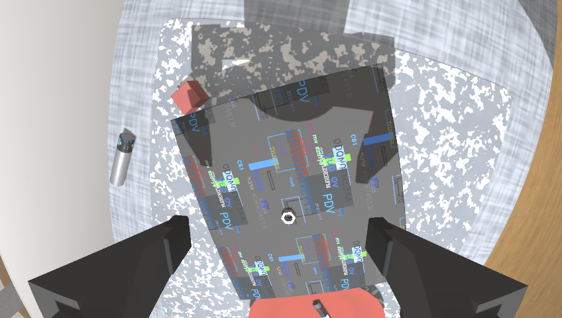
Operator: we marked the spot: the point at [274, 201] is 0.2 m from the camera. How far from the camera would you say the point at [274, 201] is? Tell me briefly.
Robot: Depth: 0.2 m.
